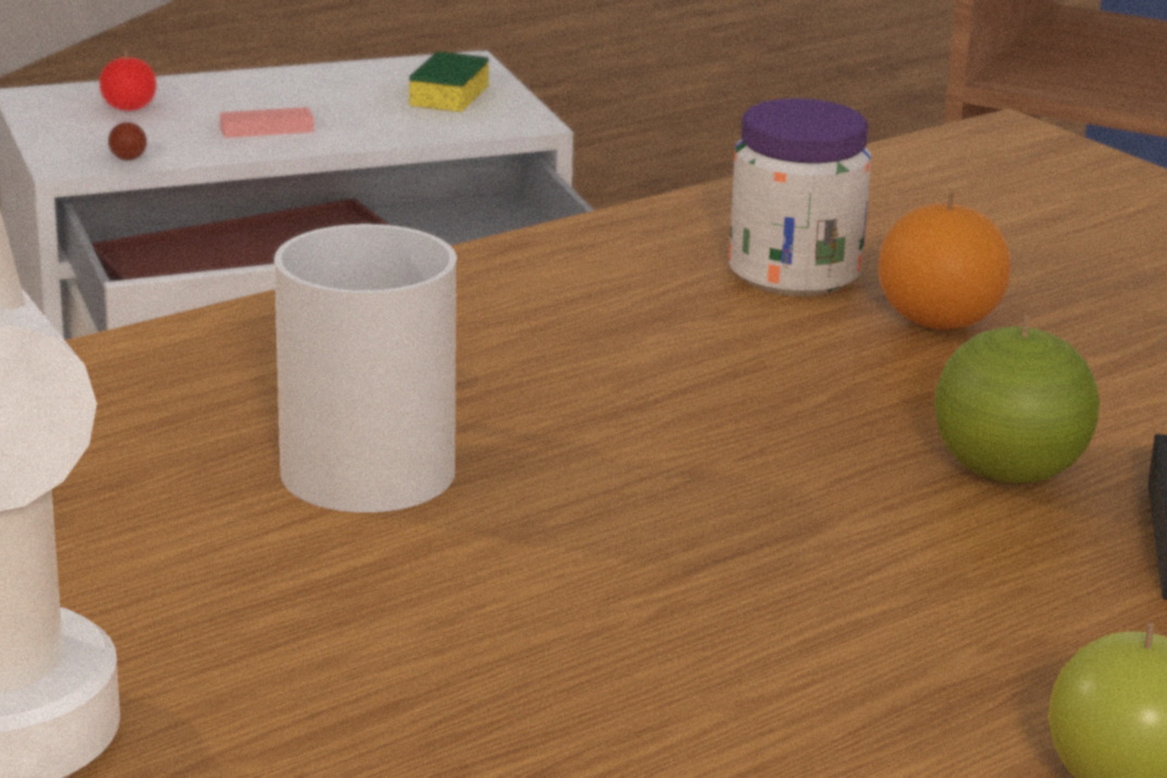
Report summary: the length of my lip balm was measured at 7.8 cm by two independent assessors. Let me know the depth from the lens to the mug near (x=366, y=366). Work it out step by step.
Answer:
True size ≈ 13.7 cm
Edges: (365, 225), (365, 511)
Size in the image = 511 - 225 = 286 px
Focal length ≈ 2490 px
Depth = focal length × true size / size in the image = 2490 × 13.7 / 286 = 119.3 cm
